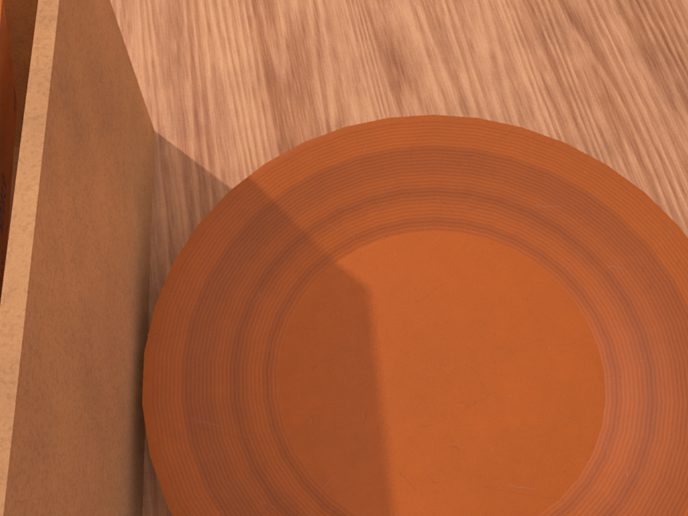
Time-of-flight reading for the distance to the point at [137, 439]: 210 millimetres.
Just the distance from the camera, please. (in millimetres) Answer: 210
